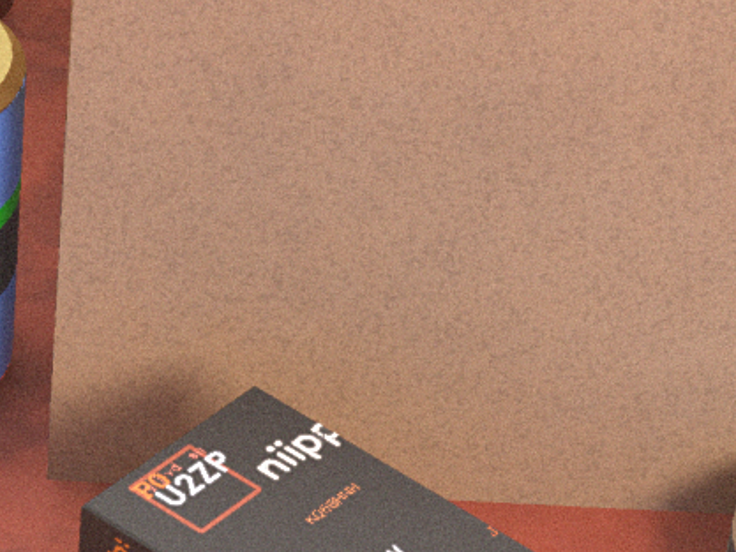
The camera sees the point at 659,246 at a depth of 115 cm.
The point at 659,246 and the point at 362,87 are 9.9 cm apart.
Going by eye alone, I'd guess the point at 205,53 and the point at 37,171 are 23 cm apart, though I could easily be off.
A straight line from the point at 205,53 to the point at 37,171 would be 21.6 cm long.
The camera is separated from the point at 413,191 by 113.6 cm.
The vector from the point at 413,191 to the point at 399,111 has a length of 2.7 cm.
